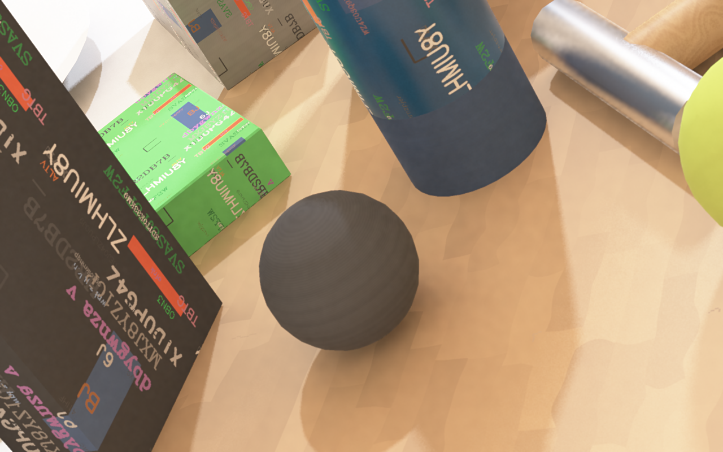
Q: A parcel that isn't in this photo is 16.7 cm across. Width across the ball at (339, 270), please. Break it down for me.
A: Distance ≈ 57.1 cm
Edge pixels: (259, 270), (418, 270)
Apparent span = 418 - 259 = 159 px
Focal length ≈ 1640 px
Actual span = distance · apparent span / focal length = 57.1 · 159 / 1640 = 5.5 cm
